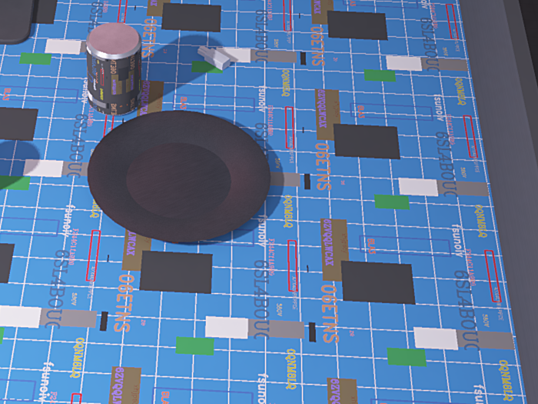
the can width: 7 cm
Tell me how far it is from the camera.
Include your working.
True size = 7.0 cm (as stated)
Opposite edges: (87, 68), (141, 68)
Apparent size = 141 - 87 = 54 px
Focal length ≈ 1370 px
Depth = focal length · true size / apparent size = 1370 · 7.0 / 54 = 177.6 cm
